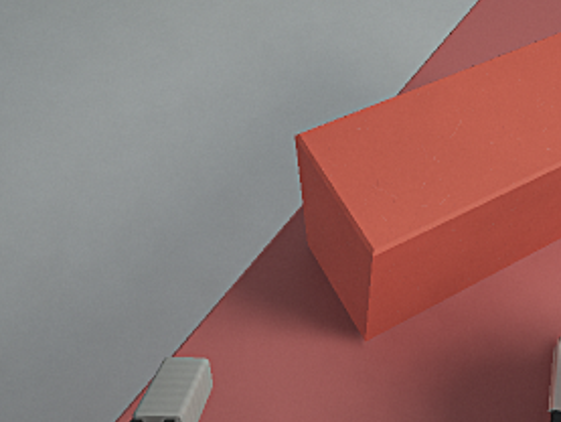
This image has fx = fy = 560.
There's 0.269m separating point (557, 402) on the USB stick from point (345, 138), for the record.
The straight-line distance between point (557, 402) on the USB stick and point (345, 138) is 0.269m.
